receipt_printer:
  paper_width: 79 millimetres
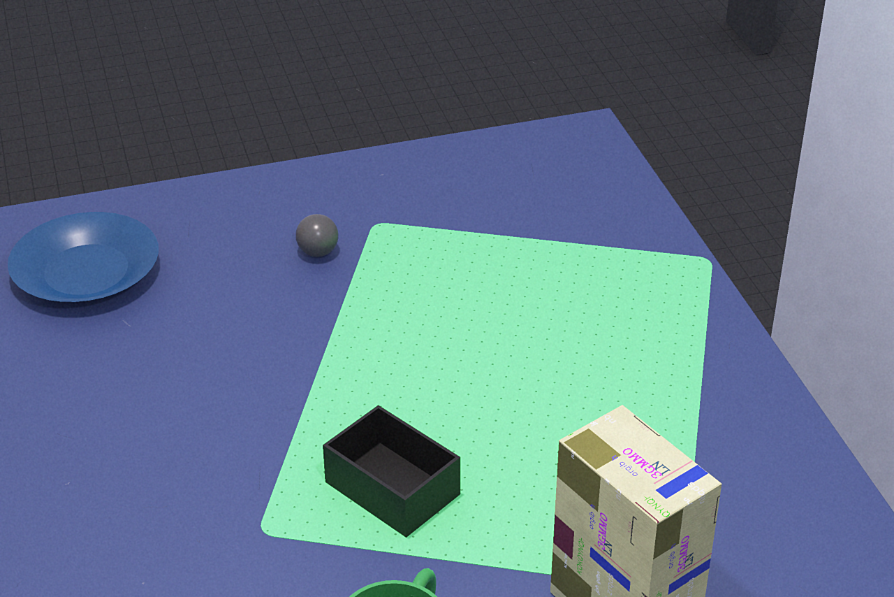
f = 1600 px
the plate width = 146 millimetres
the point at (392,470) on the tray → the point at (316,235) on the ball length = 309 millimetres
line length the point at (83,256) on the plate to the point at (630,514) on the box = 716 millimetres
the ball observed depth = 1581 millimetres
